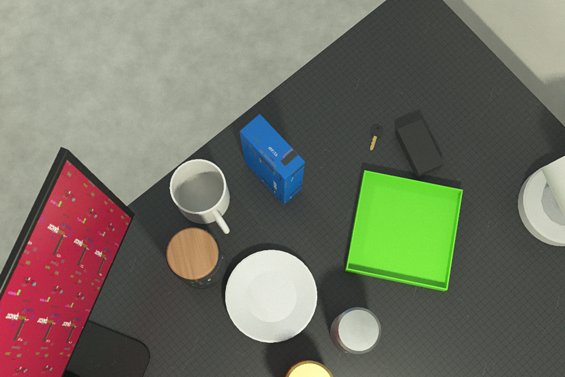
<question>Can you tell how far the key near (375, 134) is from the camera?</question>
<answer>Approximately 124.3 cm</answer>
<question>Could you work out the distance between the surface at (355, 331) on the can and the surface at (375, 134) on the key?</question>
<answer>Approximately 35.5 cm</answer>
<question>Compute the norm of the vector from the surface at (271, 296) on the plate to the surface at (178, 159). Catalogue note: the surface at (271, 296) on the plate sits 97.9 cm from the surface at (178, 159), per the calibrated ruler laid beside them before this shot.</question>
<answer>97.9 cm</answer>
